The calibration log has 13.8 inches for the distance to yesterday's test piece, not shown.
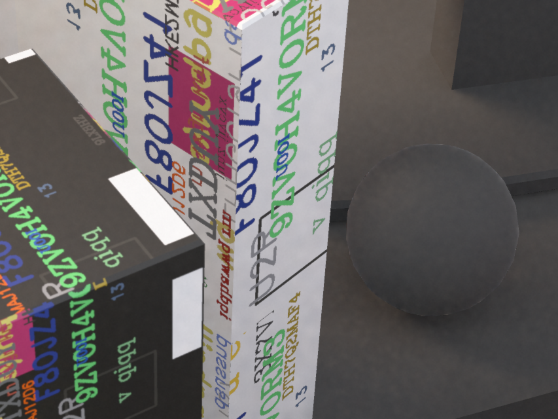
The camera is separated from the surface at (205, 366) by 18 inches.
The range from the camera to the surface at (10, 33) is 17.3 inches.
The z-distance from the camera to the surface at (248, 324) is 17.5 inches.
